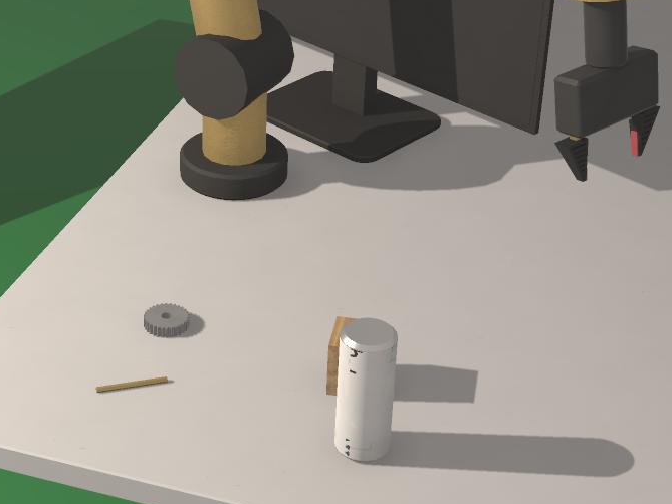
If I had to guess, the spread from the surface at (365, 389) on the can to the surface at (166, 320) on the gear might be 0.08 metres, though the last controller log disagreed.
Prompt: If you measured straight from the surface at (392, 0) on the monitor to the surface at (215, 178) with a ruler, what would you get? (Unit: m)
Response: 0.32 metres

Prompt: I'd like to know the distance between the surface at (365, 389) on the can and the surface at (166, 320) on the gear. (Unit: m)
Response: 0.3 metres

